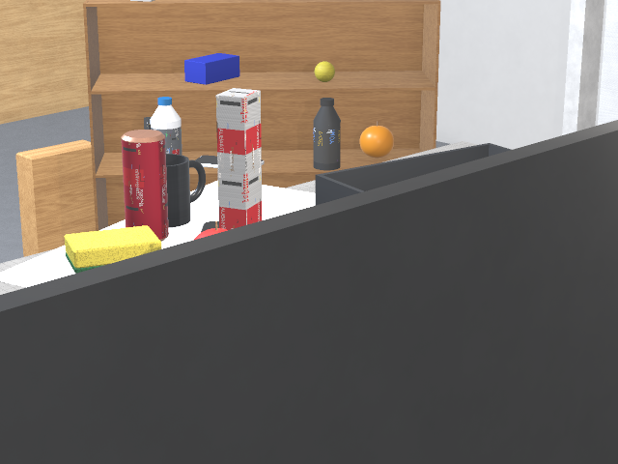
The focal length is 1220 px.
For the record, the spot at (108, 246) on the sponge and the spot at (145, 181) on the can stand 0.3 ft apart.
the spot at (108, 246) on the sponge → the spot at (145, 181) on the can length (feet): 0.3
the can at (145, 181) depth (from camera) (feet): 4.1
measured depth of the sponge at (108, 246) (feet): 3.9
